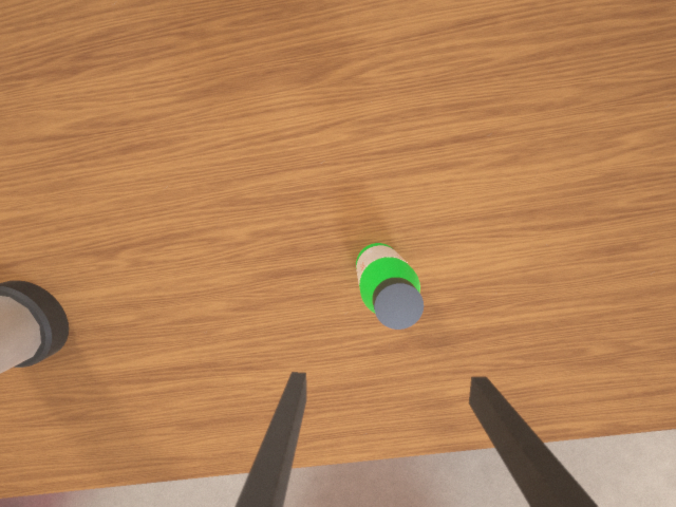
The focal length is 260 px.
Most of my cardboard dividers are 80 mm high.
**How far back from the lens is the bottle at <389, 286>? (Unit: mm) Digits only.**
159

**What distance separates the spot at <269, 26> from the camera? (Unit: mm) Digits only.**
221

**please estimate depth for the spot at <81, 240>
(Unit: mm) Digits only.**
264

